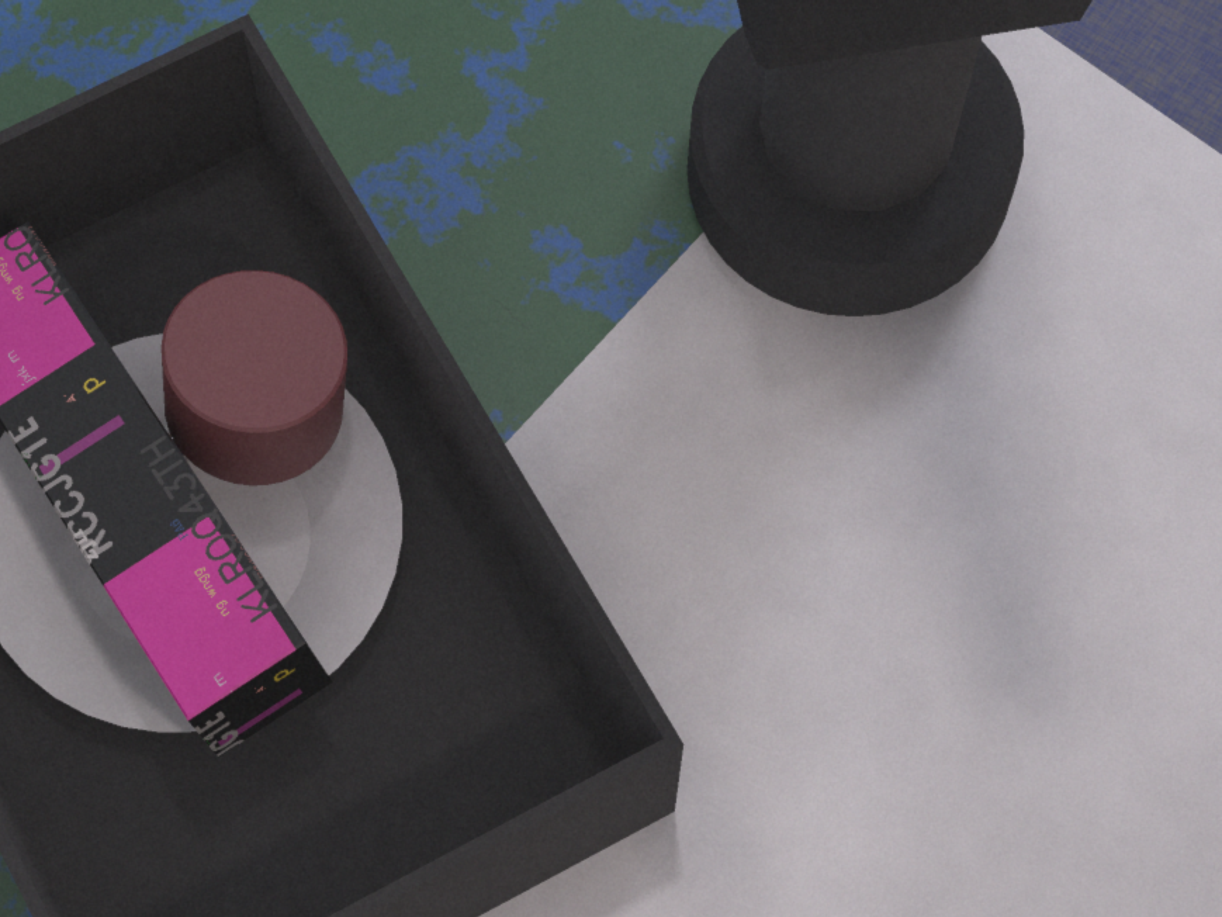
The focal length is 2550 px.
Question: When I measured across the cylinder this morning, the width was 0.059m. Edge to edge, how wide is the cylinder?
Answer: 0.059m.

